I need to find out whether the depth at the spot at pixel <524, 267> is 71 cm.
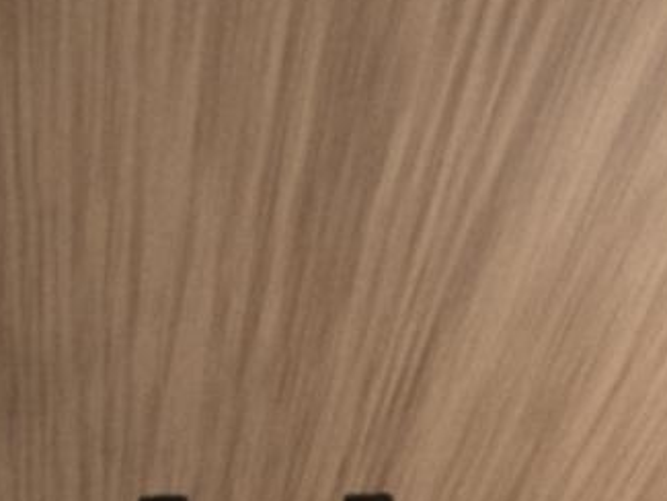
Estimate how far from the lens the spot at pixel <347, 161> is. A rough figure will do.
About 15 cm
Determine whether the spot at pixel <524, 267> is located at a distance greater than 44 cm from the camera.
Nope
